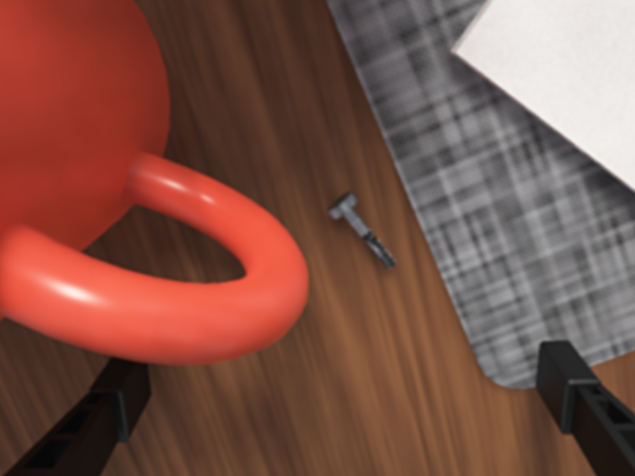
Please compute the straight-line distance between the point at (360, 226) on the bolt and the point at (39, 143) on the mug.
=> 0.077 metres
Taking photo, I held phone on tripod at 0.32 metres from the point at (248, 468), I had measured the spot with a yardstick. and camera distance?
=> 0.32 metres
